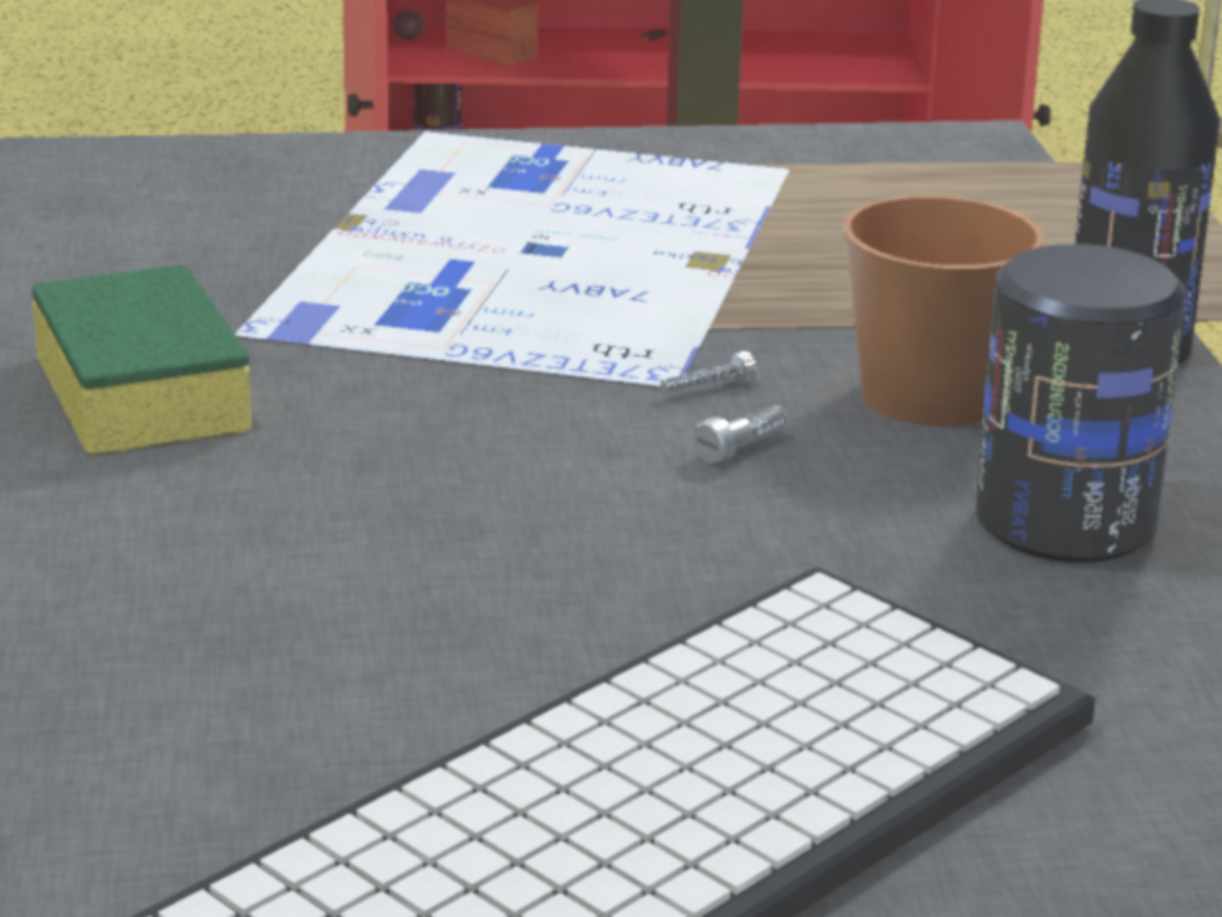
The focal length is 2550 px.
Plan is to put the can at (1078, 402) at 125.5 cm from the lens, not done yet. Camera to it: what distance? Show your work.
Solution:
Physical span ~ 12.5 cm
Endpoints: (1065, 559), (1094, 246)
Span in pixels = sqrt((1094 - 1065)**2 + (559 - 246)**2) = 314 px
Depth = focal length * physical span / span in pixels = 2550 * 12.5 / 314 = 101.5 cm
